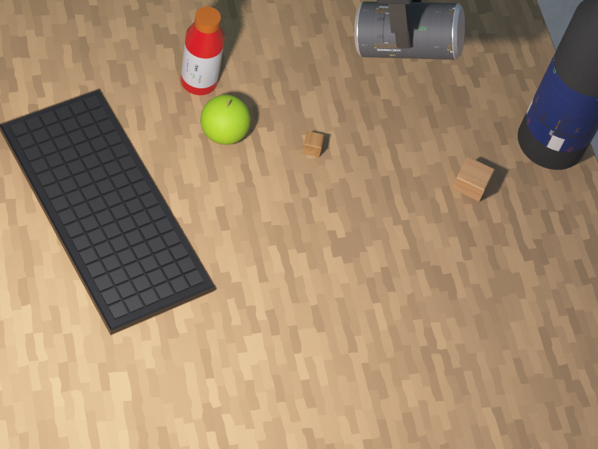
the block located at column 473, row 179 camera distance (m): 1.7
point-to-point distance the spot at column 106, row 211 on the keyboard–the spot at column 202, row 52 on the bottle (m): 0.2
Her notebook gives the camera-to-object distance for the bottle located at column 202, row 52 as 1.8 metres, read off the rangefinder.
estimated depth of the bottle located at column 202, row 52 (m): 1.8
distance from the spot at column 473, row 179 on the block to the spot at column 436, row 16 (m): 0.2
